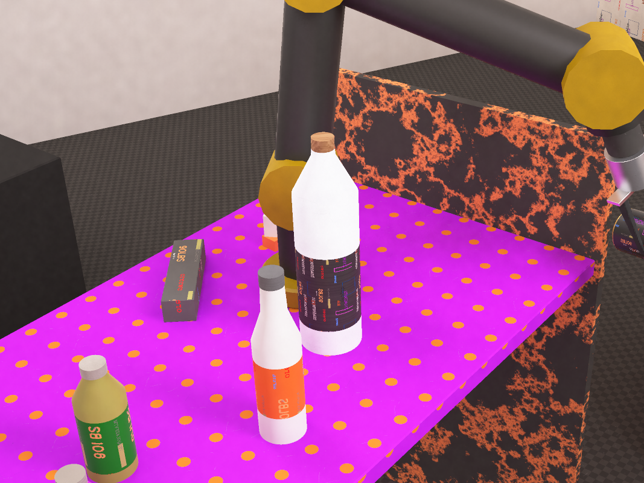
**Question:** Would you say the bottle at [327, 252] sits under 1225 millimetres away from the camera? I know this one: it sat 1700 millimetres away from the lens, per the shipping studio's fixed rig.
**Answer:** No.

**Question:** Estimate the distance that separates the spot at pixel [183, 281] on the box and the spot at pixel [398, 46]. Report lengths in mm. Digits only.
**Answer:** 4264

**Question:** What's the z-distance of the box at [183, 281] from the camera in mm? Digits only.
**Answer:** 1968

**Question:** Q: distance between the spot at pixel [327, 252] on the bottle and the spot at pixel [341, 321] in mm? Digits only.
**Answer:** 154

